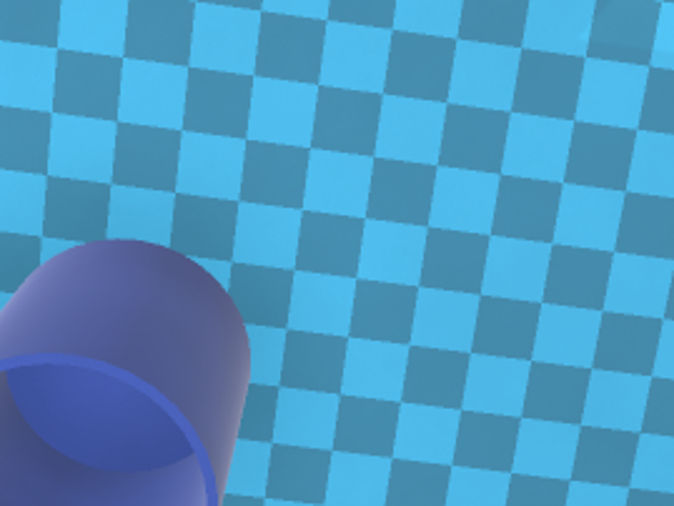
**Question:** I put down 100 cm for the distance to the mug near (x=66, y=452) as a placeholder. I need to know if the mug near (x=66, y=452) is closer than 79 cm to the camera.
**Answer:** Yes

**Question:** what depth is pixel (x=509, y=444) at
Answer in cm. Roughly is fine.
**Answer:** 51

